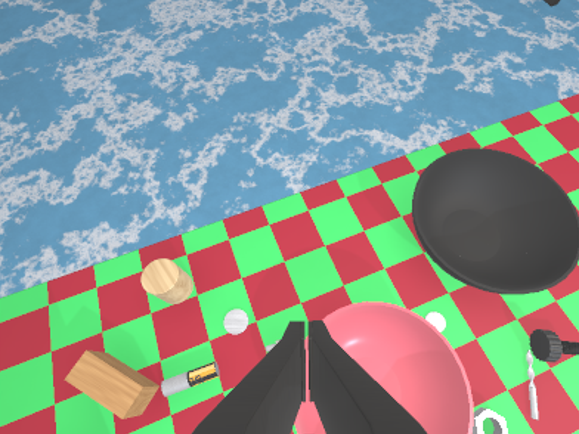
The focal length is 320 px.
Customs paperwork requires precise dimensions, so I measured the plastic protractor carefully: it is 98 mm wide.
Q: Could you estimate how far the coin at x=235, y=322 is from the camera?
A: 323 mm
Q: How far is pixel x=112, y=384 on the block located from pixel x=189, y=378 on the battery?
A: 62 mm
